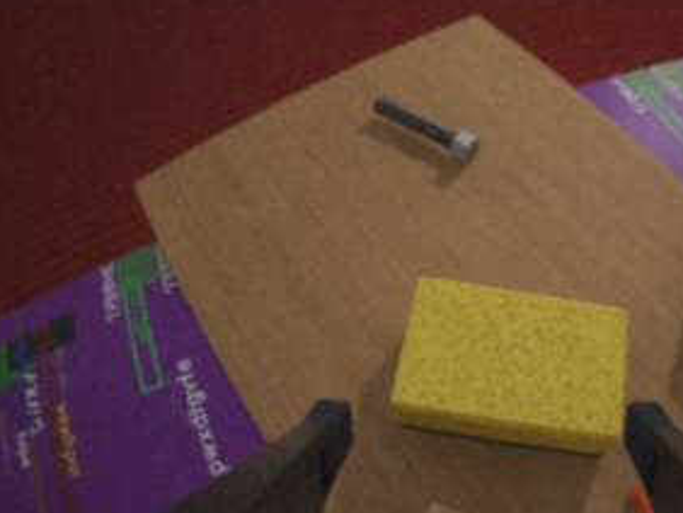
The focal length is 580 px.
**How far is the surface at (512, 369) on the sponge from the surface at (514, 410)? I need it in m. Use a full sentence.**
Between the surface at (512, 369) on the sponge and the surface at (514, 410), the distance is 0.017 meters.

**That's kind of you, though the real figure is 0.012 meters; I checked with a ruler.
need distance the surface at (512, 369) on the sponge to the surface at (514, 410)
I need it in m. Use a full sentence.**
In the real scene, the surface at (512, 369) on the sponge and the surface at (514, 410) are separated by 0.012 meters, point to point.

